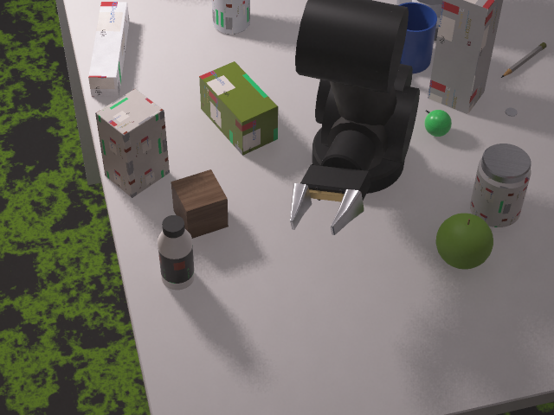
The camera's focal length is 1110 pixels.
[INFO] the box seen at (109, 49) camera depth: 1.83 m
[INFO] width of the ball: 0.04 m
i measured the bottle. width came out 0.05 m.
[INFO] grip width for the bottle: 0.05 m
